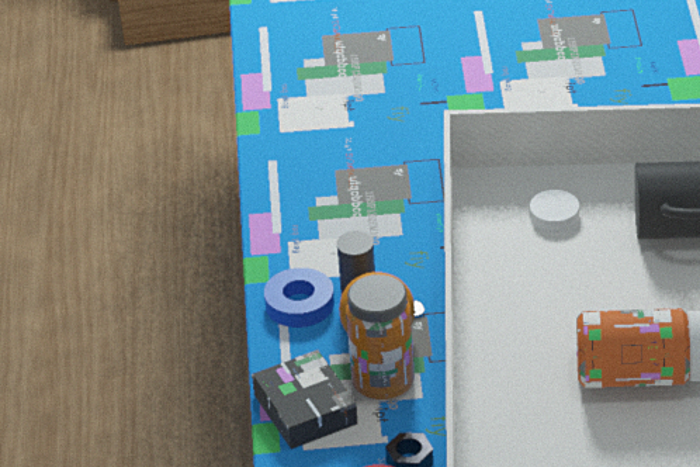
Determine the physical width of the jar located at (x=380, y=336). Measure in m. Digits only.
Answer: 0.06
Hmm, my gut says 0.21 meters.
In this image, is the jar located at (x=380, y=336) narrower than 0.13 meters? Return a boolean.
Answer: True
